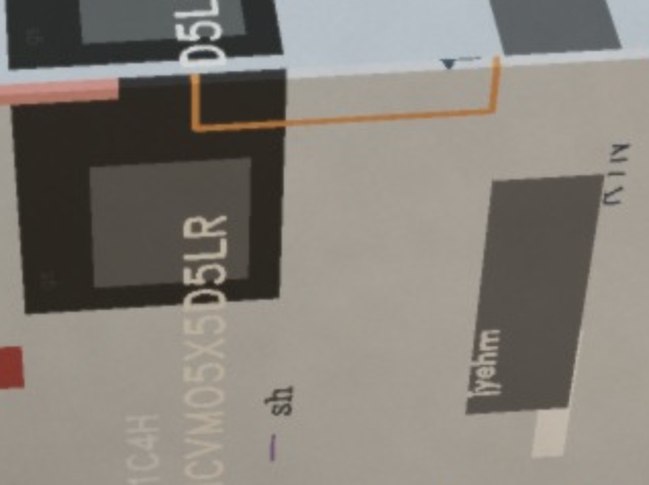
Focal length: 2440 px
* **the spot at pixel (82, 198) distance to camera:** 0.275 m
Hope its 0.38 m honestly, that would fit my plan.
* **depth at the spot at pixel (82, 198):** 0.275 m
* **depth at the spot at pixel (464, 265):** 0.29 m
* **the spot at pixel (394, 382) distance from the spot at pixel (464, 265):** 0.021 m
